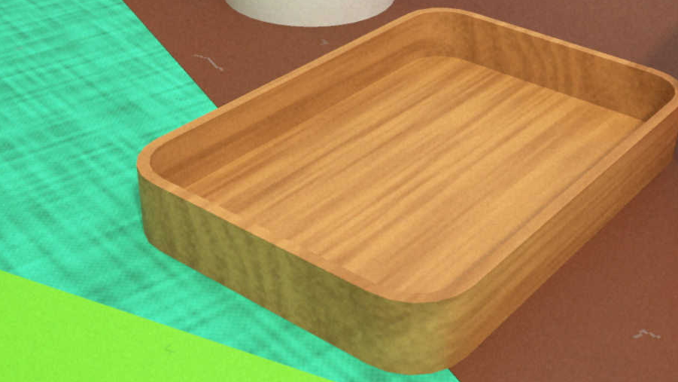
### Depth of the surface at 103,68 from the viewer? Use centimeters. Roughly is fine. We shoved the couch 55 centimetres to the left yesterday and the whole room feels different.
Relative to the camera, the surface at 103,68 sits at a depth of 31 centimetres.

